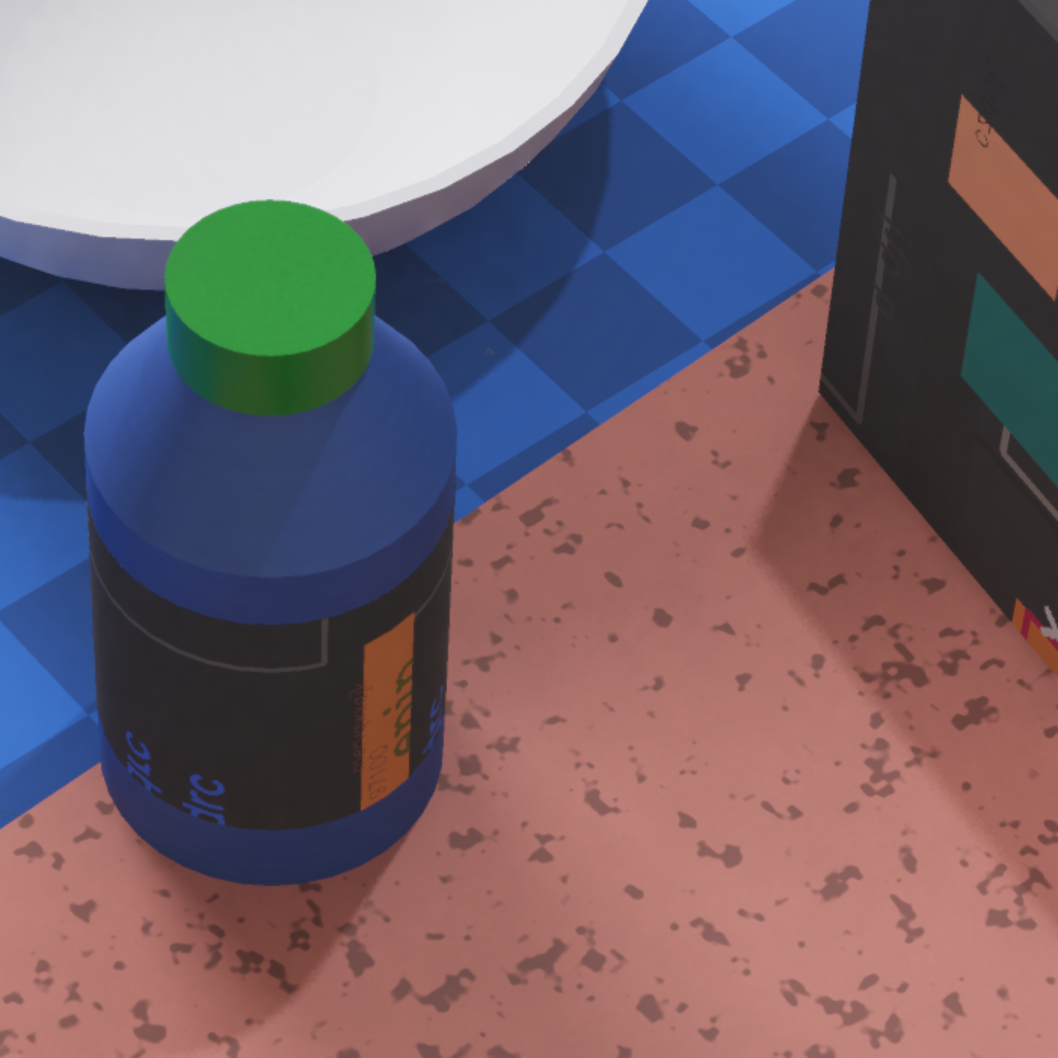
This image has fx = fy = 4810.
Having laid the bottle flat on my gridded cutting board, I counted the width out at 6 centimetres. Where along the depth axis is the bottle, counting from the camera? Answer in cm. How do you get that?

Actual span ≈ 6.0 cm, as given
Edge pixels: (89, 542), (452, 542)
Span in the image = 452 − 89 = 363 px
Depth = focal length × actual span / span in the image = 4810 × 6.0 / 363 = 79.5 cm
